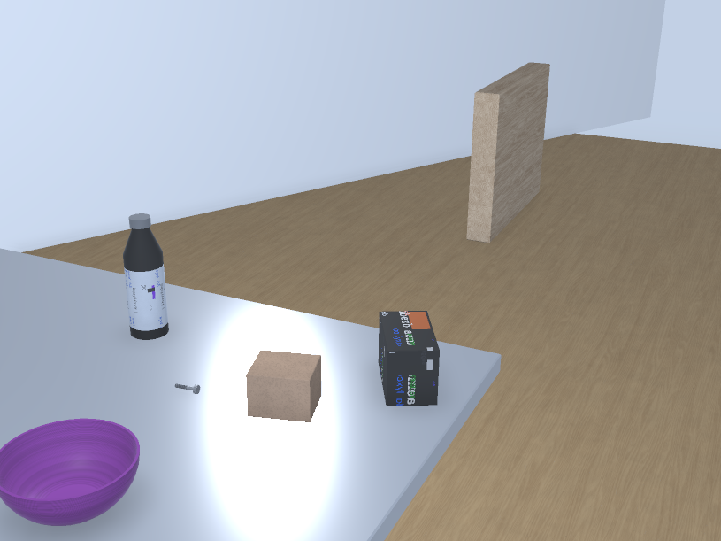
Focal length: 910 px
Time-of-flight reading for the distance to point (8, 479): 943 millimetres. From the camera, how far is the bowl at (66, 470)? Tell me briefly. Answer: The bowl at (66, 470) sits 993 millimetres from the camera.
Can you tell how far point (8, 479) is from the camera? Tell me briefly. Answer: In camera coordinates, point (8, 479) has a depth of 943 millimetres.
